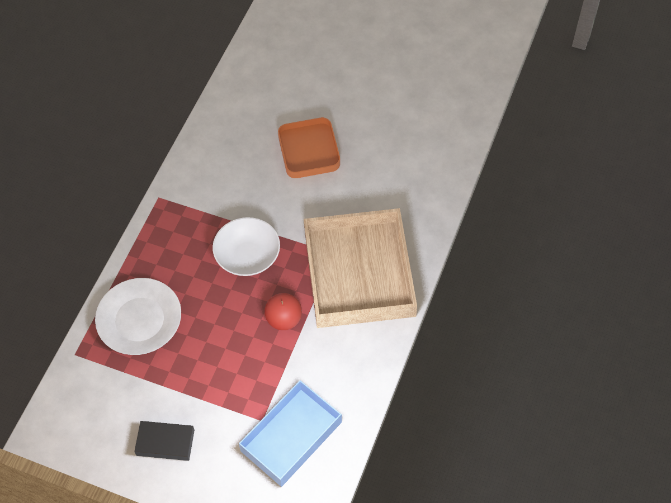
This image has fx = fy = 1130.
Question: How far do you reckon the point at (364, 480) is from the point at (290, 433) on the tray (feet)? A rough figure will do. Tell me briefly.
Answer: I'd say 3 ft.

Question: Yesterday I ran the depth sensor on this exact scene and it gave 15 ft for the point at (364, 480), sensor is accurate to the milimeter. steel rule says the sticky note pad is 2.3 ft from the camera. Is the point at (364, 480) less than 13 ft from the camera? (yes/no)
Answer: no

